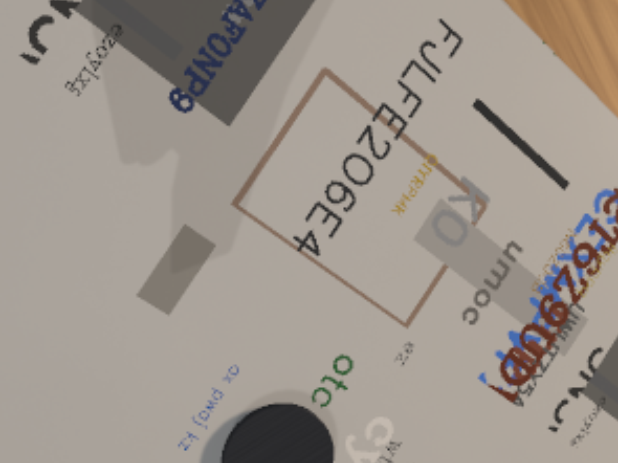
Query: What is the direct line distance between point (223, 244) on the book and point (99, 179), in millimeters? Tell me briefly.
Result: Just about 24 mm.
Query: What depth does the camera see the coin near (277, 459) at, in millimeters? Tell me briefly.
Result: Roughly 117 mm.
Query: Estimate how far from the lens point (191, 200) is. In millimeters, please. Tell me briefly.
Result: That's 112 mm.
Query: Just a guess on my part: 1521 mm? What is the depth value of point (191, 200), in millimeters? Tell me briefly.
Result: 112 mm from the camera.
